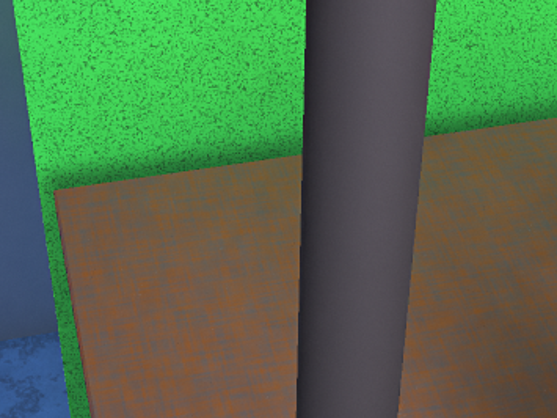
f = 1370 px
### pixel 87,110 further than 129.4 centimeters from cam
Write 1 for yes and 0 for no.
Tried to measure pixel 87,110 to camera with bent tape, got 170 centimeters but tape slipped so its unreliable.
0

